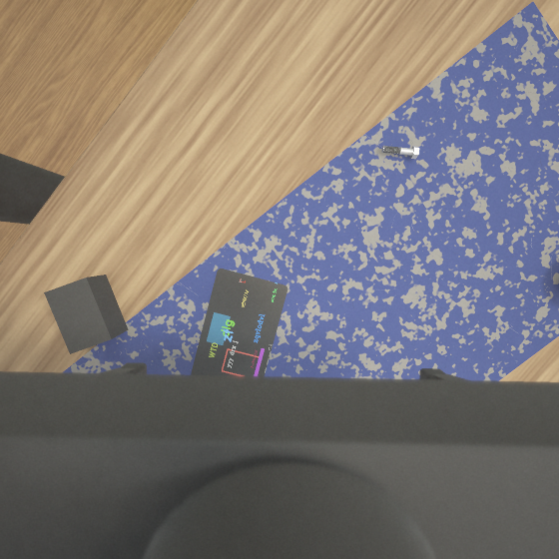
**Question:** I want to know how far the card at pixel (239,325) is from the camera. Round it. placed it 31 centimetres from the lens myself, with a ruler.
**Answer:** Depth: 31 centimetres.

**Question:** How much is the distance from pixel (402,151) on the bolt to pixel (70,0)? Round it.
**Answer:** I get 132 centimetres.

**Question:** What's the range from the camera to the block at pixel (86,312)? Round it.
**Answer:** The depth is 27 centimetres.

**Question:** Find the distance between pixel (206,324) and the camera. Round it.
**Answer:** The depth is 31 centimetres.

